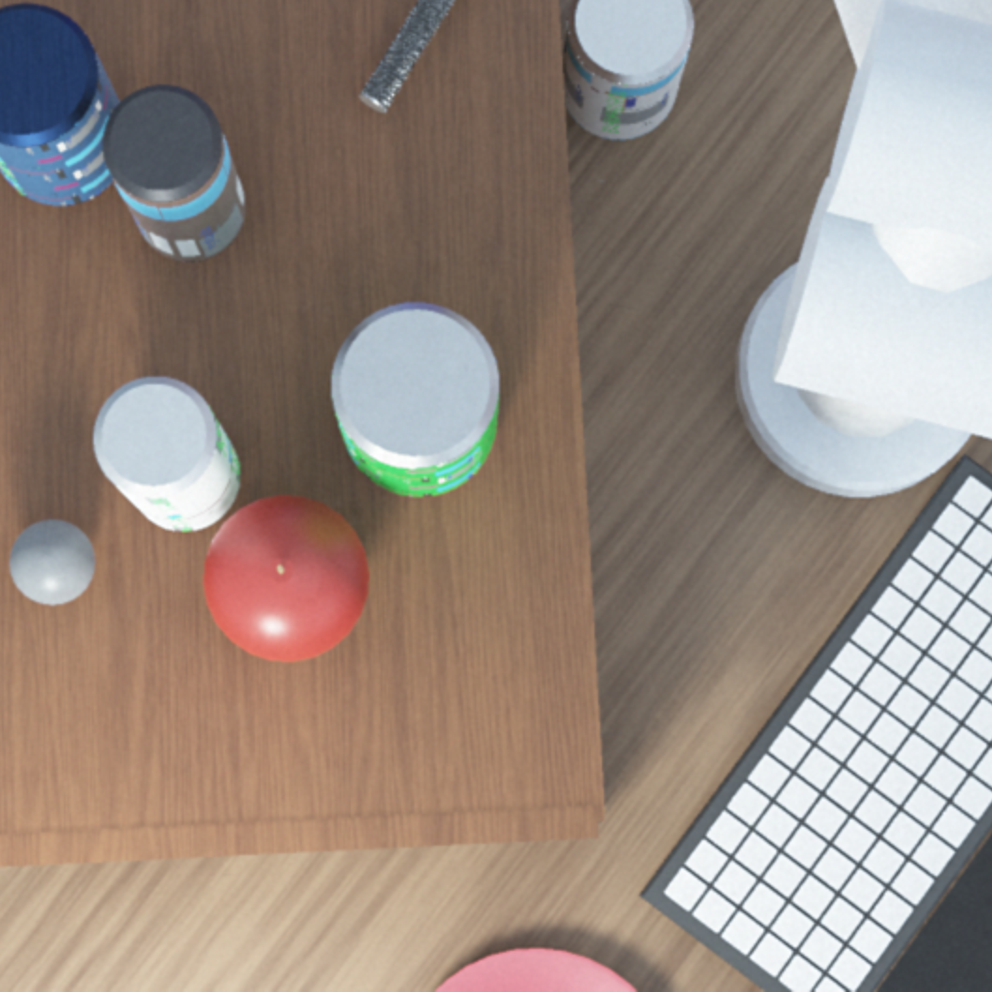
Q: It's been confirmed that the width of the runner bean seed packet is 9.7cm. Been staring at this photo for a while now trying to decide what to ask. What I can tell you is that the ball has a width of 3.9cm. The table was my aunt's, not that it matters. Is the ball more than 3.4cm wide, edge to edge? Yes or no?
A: Yes
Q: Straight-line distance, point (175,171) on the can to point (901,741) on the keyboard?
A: Roughly 54.1cm
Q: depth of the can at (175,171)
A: Roughly 119.2cm
